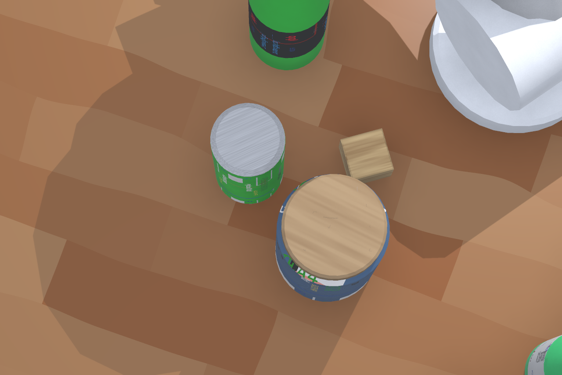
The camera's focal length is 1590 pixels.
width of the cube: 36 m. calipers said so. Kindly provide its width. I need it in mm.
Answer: That 36 m doesn't fit this picture. I'd estimate 36mm.
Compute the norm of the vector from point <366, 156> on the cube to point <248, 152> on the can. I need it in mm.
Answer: 136mm
